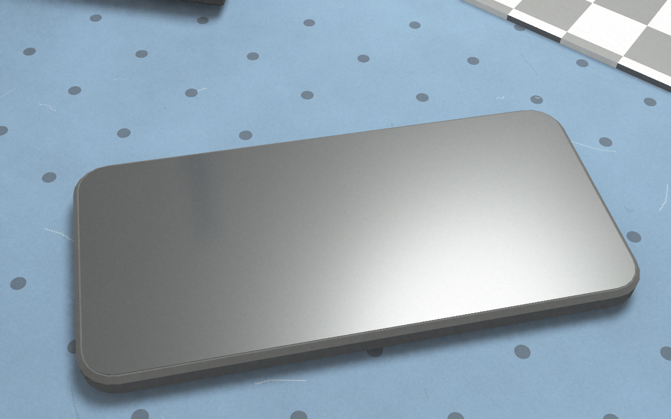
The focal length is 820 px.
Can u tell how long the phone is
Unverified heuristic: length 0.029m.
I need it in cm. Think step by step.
Distance from the camera ≈ 24.2 cm
Edge pixels: (74, 286), (599, 194)
Span in pixels = √((599 - 74)² + (286 - 194)²) = 533 px
True span = distance from the camera × span in pixels / focal length = 24.2 × 533 / 820 = 15.7 cm
